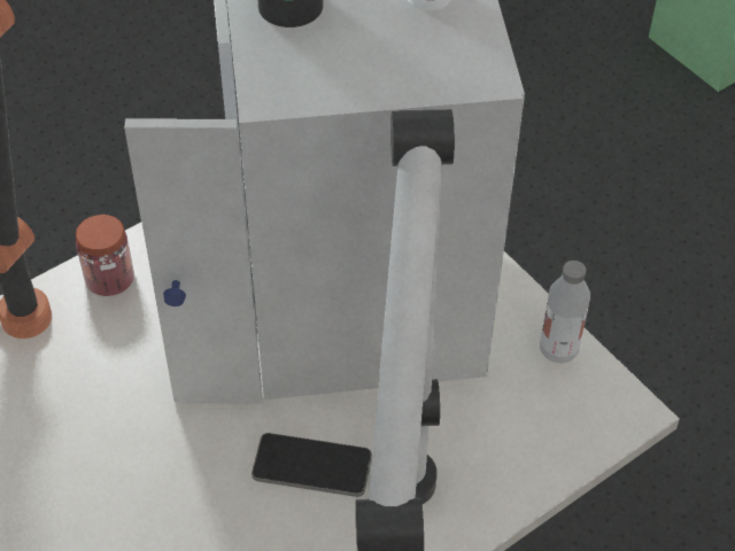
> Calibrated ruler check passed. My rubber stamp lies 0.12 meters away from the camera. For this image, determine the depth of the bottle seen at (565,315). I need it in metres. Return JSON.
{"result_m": 1.88}
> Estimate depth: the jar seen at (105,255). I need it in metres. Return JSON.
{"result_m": 1.96}
